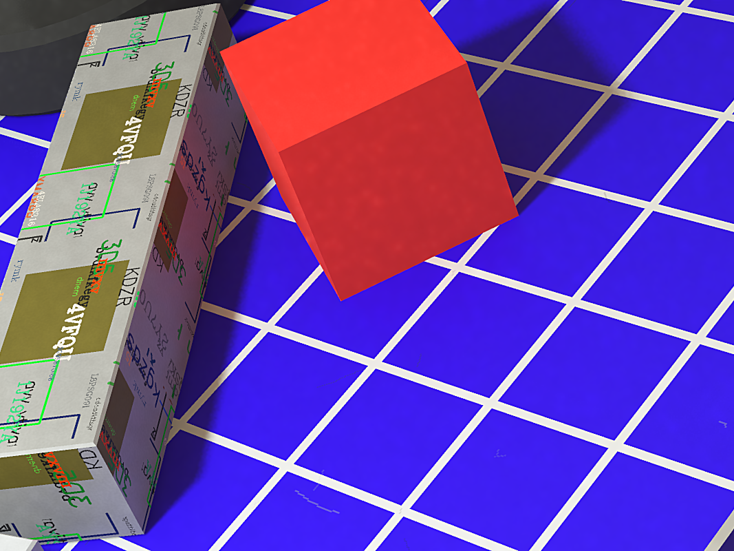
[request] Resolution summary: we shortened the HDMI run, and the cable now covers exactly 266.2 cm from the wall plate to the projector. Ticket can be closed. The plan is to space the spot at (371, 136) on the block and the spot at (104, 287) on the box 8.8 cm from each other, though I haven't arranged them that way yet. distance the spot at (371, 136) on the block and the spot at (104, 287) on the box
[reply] 8.7 cm.
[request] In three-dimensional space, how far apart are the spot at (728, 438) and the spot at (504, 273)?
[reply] 9.9 cm.
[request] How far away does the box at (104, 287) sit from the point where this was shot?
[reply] 65.9 cm.
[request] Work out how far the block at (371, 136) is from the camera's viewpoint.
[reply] 65.3 cm.
